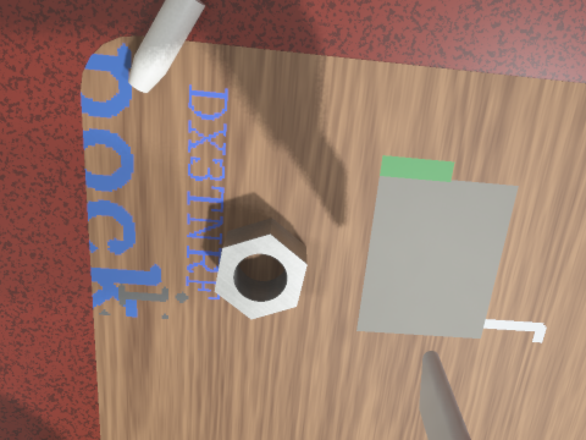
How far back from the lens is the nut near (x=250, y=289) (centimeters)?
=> 17.2 centimeters
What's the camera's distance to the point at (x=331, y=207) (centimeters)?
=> 17 centimeters
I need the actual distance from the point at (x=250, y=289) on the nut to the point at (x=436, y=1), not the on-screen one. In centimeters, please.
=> 10.2 centimeters
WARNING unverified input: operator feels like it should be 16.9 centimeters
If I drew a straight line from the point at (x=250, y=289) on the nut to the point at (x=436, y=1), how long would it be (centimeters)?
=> 10.2 centimeters
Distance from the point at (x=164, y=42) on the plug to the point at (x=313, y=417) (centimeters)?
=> 13.9 centimeters
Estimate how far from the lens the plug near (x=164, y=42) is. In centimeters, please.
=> 14.3 centimeters
